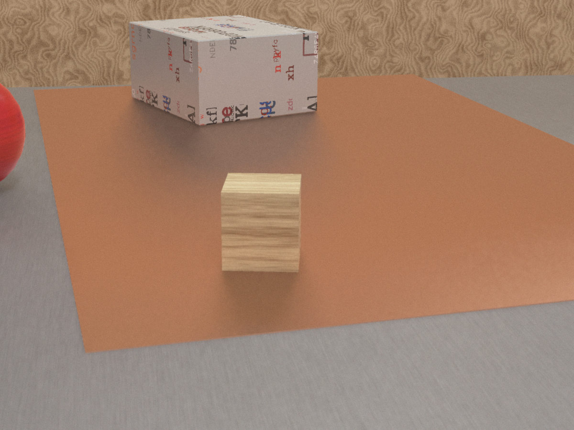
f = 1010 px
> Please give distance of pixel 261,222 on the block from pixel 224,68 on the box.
About 27.5 centimeters.
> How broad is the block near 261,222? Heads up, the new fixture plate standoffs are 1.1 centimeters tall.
About 3.1 centimeters.
